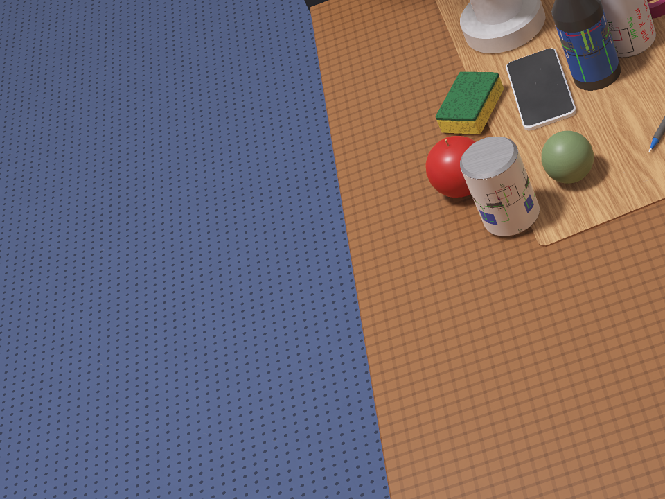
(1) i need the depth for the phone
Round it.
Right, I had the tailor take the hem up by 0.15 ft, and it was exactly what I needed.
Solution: ~7 ft.
